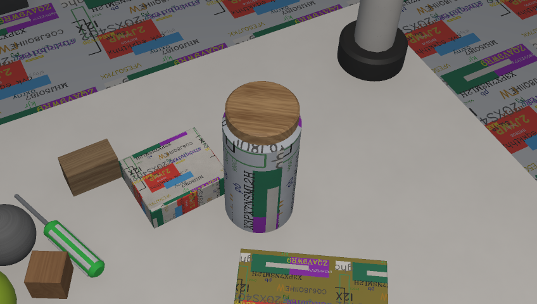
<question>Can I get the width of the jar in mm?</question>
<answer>65 mm</answer>
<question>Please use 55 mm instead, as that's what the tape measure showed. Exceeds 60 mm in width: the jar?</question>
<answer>nope</answer>
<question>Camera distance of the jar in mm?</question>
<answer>489 mm</answer>
